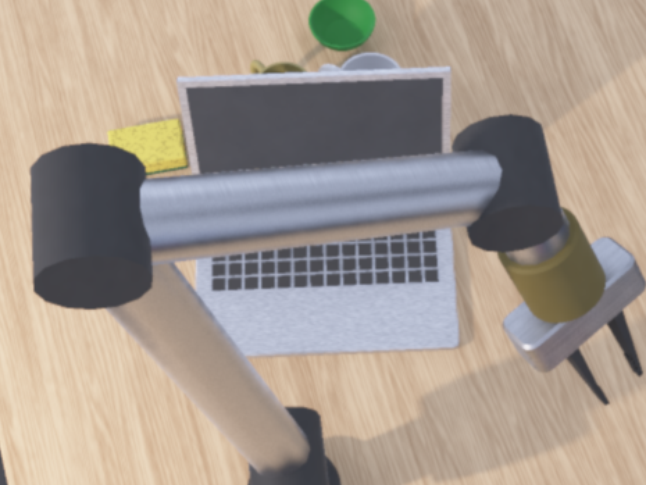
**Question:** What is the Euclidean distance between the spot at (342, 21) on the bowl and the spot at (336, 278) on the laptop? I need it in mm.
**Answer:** 373

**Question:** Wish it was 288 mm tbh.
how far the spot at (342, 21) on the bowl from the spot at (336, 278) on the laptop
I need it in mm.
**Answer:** 373

